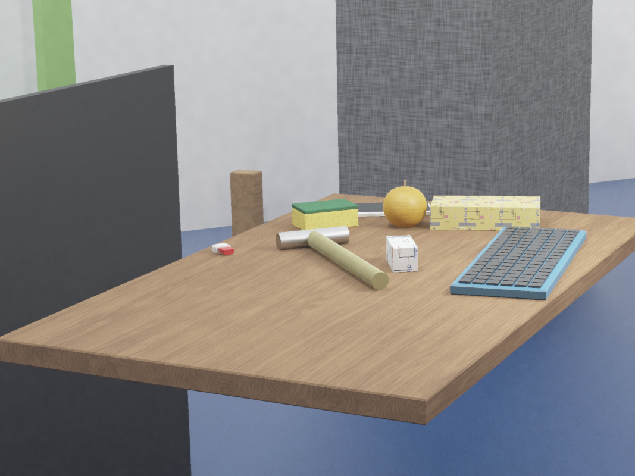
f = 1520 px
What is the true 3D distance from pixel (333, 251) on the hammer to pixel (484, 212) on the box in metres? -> ~0.31 m
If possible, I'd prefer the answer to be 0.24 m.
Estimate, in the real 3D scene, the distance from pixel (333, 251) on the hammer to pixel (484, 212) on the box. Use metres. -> ~0.31 m
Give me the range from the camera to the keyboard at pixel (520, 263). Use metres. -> ~2.12 m
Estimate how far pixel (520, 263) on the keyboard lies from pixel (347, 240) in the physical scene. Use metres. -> ~0.31 m
